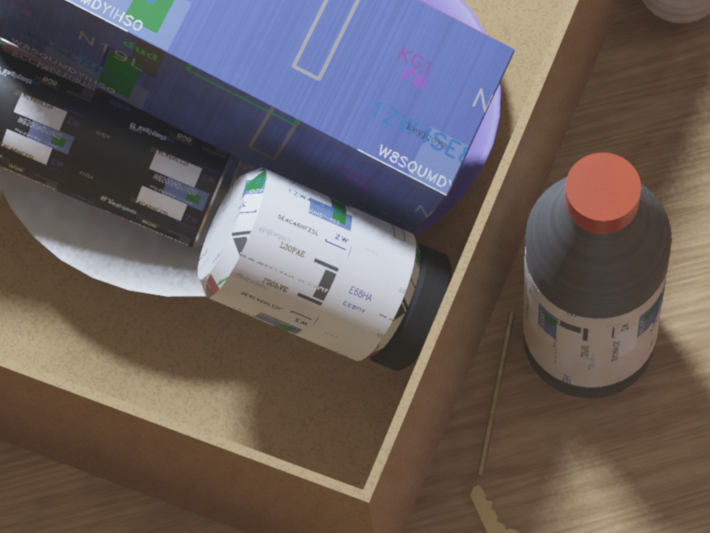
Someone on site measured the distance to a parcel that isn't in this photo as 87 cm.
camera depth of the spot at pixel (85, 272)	115 cm
